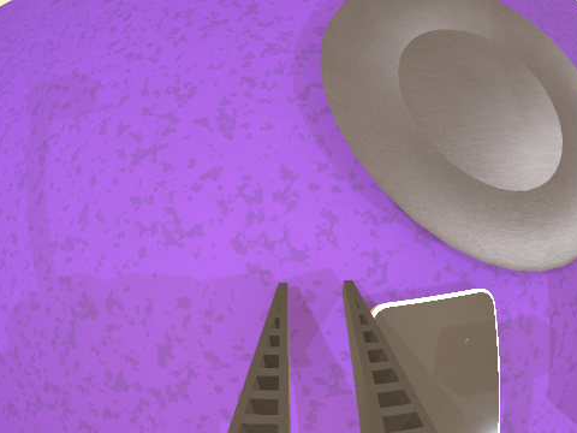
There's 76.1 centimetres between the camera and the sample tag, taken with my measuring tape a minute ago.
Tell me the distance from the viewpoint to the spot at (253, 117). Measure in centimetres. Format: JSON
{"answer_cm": 17.9}
